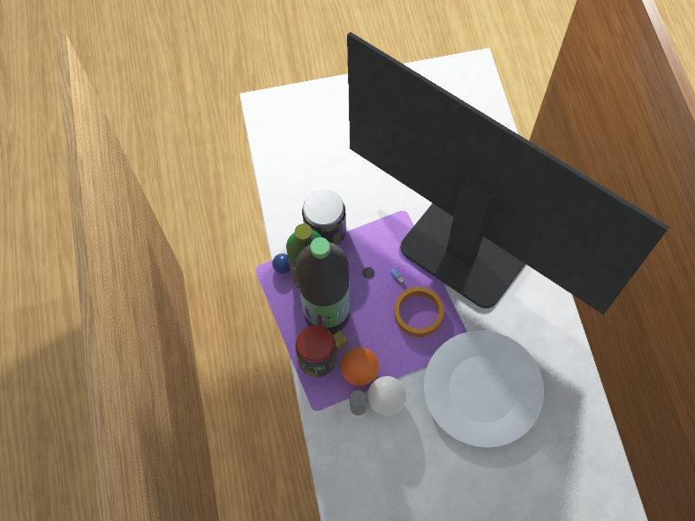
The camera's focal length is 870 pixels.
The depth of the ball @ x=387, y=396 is 153 centimetres.
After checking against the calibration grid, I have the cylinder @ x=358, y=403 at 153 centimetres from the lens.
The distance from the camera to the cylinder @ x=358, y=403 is 153 centimetres.
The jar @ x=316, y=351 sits 153 centimetres from the camera.
